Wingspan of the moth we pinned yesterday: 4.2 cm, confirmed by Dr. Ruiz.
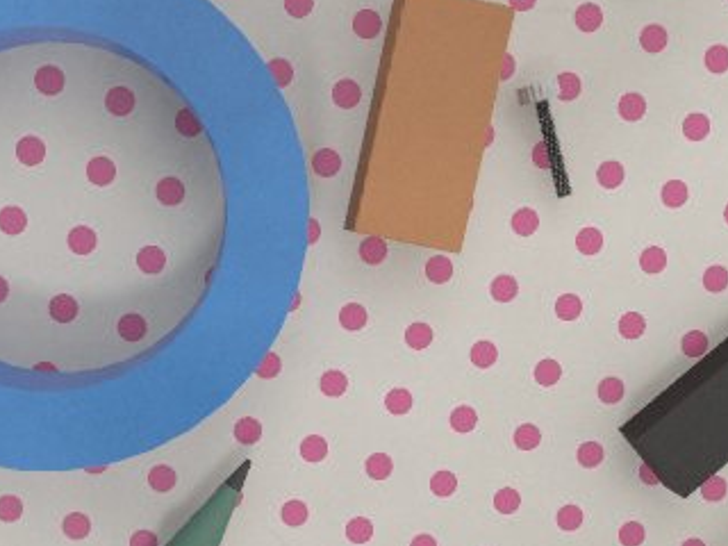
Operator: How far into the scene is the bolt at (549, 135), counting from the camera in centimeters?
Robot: ~24.9 cm
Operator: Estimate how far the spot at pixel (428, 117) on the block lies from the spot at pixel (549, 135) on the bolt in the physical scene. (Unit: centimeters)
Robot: ~3.2 cm
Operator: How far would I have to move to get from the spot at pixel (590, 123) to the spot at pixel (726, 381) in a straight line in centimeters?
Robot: ~6.8 cm
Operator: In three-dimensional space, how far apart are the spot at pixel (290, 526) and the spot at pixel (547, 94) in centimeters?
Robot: ~11.8 cm
